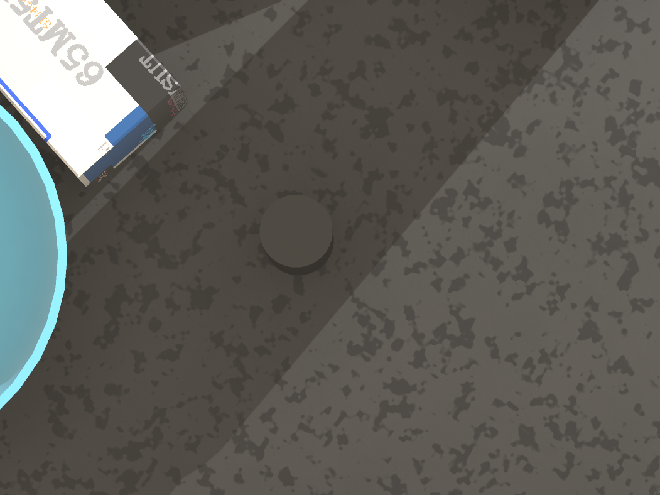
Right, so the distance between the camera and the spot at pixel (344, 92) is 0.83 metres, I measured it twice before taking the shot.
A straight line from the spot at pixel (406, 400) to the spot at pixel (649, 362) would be 0.073 metres long.
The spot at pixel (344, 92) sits 0.83 metres from the camera.
